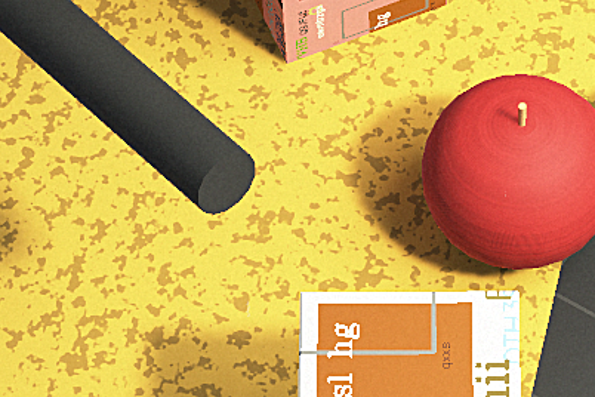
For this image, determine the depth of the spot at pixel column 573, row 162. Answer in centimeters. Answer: 98.6
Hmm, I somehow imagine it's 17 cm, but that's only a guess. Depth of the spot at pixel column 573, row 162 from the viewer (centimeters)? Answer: 98.6
